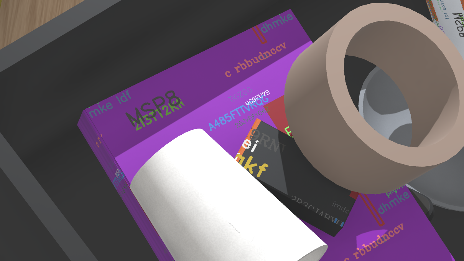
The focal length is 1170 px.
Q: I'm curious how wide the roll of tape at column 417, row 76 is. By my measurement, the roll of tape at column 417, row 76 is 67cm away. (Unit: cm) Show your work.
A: Distance from the camera = 67.0 cm (your figure)
Edge pixels: (309, 161), (451, 41)
Size in the image = √((451 - 309)² + (161 - 41)²) = 186 px
Real size = distance from the camera · size in the image / focal length = 67.0 · 186 / 1170 = 10.7 cm
